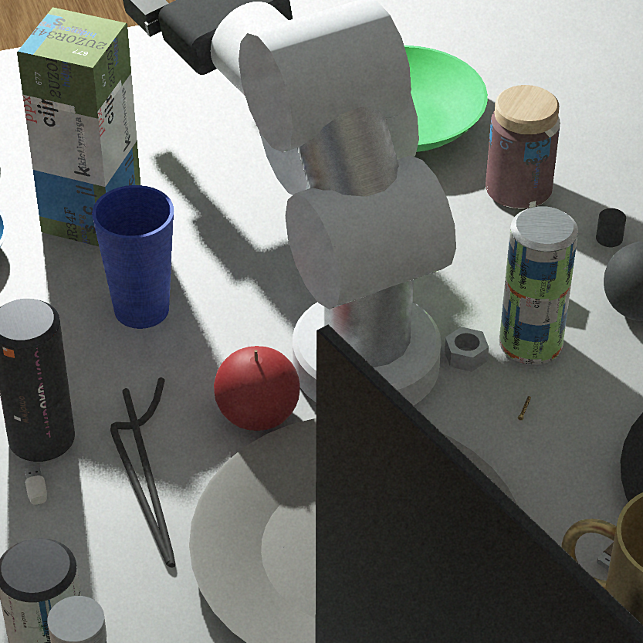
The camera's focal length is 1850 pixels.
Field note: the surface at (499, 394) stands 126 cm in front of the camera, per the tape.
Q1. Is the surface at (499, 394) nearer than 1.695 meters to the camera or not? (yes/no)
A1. Yes.

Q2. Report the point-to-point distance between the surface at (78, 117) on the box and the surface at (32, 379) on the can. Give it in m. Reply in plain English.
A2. I get 0.22 meters.

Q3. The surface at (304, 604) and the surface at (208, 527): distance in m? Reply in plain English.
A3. 0.081 meters

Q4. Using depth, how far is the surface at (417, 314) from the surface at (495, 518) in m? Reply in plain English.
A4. I get 0.515 meters.

